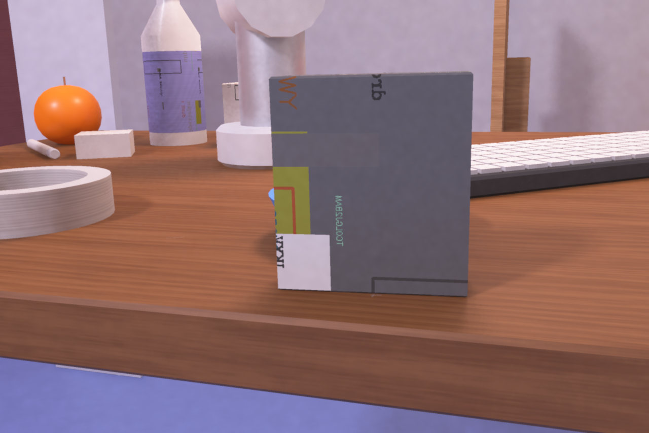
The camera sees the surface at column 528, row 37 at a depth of 2722 millimeters.
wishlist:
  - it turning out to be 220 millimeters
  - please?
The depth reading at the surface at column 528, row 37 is 2722 millimeters.
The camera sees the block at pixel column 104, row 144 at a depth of 651 millimeters.
